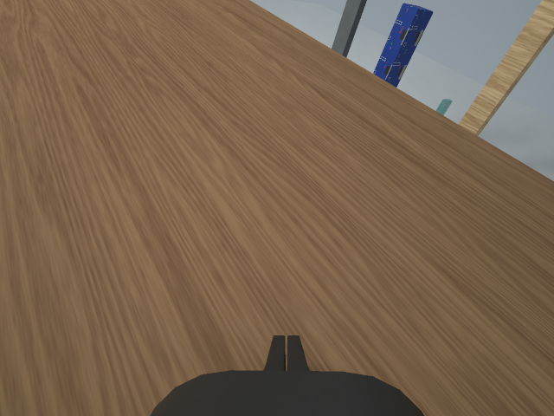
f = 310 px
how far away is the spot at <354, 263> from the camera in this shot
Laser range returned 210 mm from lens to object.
210 mm

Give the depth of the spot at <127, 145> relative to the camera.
247 mm

